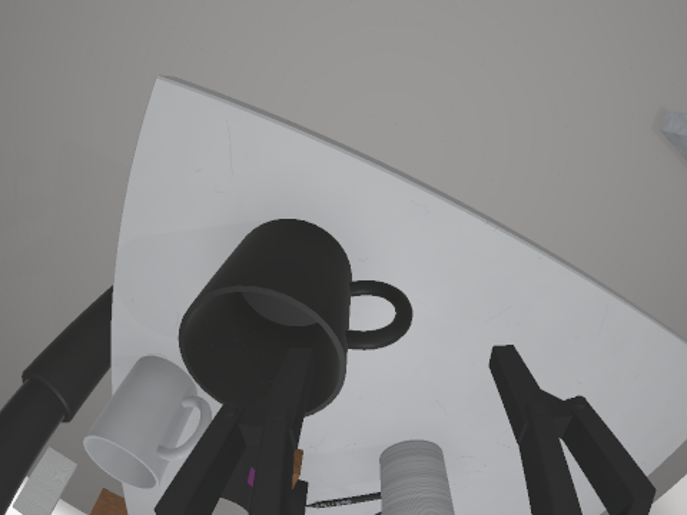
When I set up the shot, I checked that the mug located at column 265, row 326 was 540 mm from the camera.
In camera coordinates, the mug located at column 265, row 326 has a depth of 540 mm.
